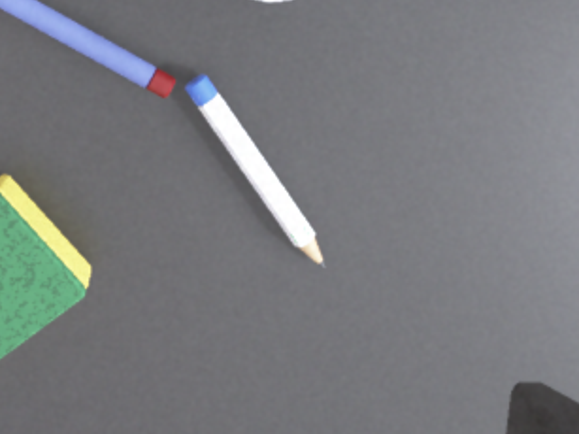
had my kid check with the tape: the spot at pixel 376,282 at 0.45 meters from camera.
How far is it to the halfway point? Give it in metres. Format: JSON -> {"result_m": 0.225}
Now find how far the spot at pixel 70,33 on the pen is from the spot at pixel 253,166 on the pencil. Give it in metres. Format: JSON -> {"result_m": 0.104}
